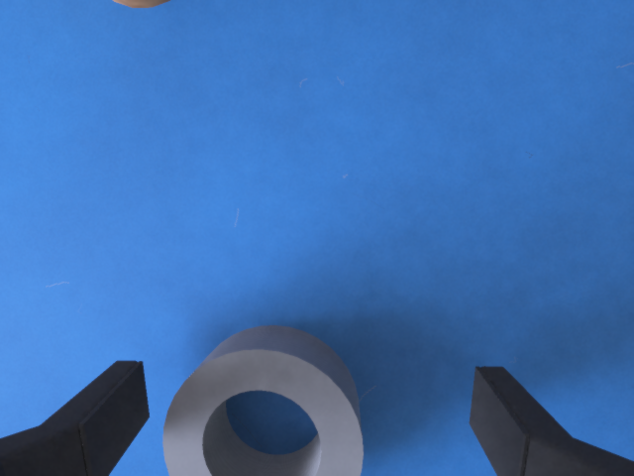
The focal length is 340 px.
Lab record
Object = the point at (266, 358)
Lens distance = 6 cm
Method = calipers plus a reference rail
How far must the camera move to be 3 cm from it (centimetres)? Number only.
3
